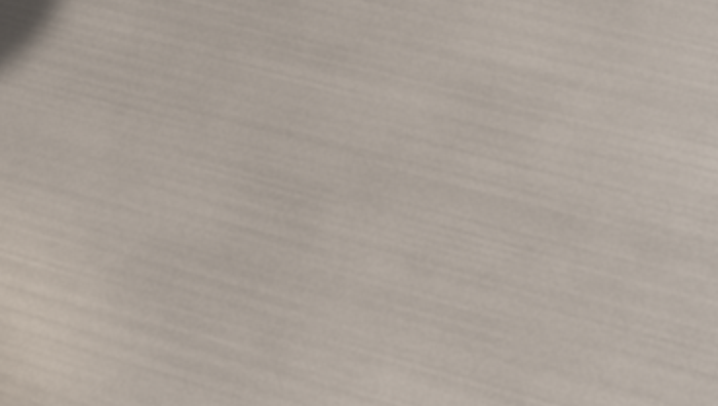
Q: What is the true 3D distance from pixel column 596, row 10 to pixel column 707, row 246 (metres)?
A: About 0.048 metres
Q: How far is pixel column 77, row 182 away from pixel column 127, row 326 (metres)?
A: About 0.03 metres
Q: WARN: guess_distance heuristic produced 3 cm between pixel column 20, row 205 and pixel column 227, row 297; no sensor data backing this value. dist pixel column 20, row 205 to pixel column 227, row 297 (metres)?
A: About 0.043 metres
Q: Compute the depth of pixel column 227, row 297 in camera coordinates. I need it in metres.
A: About 0.275 metres
